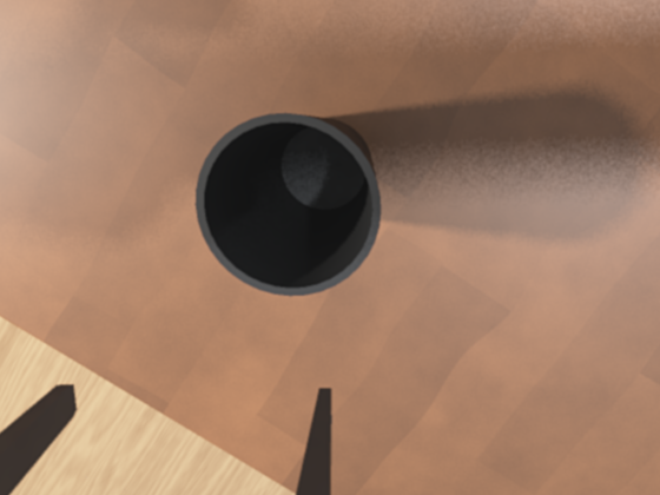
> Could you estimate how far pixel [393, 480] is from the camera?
About 37.3 centimetres
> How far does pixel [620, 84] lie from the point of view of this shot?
About 30.3 centimetres
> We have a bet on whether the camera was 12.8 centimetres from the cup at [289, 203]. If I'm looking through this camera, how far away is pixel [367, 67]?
About 31.7 centimetres
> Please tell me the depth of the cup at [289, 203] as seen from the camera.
About 32.4 centimetres
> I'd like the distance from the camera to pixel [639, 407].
About 34.3 centimetres
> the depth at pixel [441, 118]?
About 31.8 centimetres
